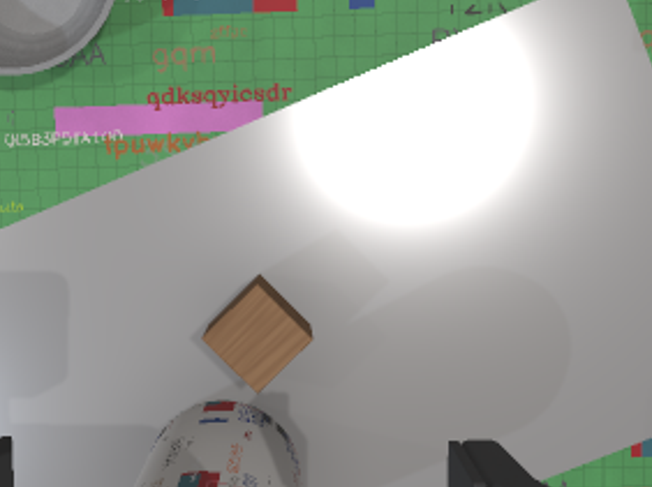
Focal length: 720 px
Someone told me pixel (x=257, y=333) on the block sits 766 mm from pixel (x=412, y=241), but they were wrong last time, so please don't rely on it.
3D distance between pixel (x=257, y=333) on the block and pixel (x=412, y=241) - 89 mm
